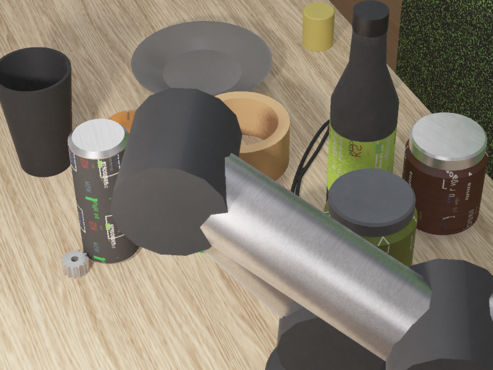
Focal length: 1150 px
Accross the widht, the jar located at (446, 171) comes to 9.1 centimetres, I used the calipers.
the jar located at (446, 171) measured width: 9.1 centimetres
